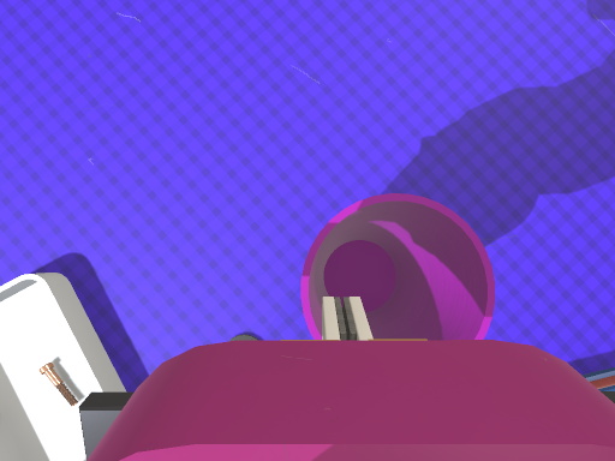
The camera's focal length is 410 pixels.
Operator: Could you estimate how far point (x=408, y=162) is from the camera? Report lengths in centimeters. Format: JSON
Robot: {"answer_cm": 27.4}
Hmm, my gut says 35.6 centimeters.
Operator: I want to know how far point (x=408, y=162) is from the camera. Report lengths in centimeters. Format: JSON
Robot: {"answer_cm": 27.4}
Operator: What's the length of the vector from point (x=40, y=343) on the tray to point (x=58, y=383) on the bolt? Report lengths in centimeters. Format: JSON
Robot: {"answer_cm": 2.9}
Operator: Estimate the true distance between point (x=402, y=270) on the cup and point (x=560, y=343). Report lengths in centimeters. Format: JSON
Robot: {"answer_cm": 11.9}
